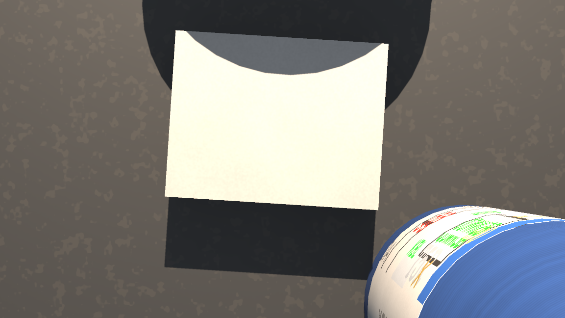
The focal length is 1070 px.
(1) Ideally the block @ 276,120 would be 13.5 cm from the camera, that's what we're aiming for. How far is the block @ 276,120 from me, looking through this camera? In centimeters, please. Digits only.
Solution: 30.1
